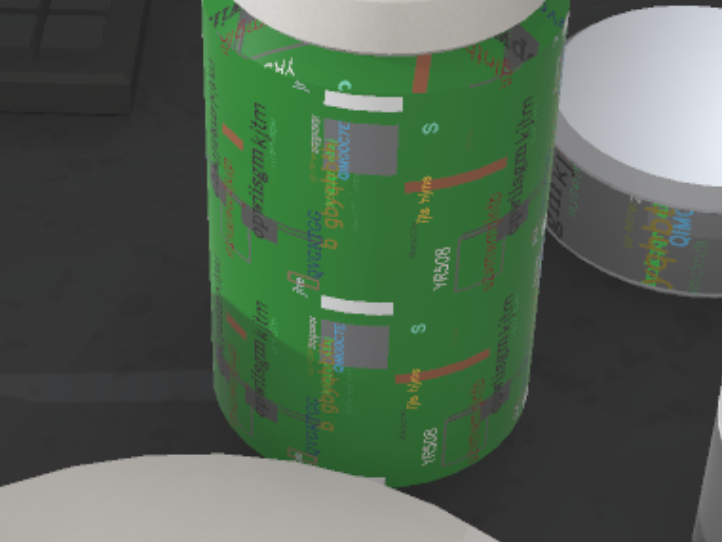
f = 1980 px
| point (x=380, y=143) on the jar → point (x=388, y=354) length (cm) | 5.4 |
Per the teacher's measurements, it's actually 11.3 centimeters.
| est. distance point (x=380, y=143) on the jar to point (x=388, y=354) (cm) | 11.3 |
